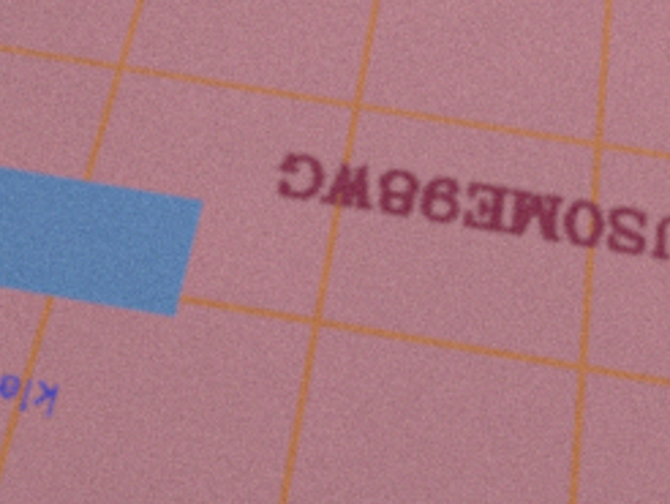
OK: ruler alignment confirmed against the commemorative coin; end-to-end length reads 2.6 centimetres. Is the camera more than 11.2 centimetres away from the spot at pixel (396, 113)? Yep.
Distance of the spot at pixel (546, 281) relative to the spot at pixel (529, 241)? Just about 0.7 centimetres.
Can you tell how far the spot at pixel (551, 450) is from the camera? It's about 14.1 centimetres away.
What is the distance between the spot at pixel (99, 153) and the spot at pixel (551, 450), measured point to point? I'd say 7.6 centimetres.
